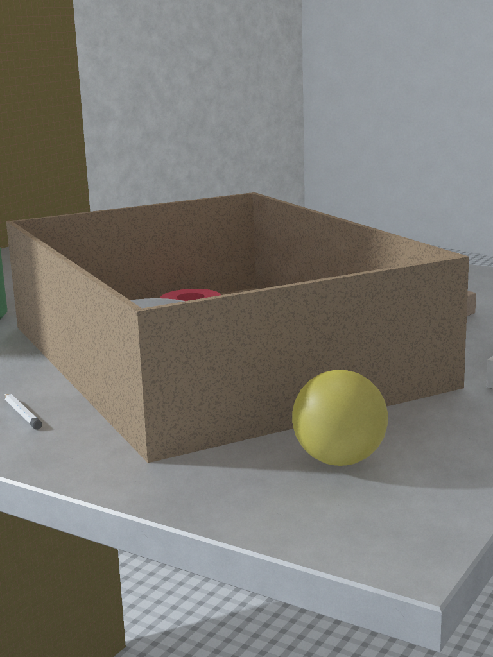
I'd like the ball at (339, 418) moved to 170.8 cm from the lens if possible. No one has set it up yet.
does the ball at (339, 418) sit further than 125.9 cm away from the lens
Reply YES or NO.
NO

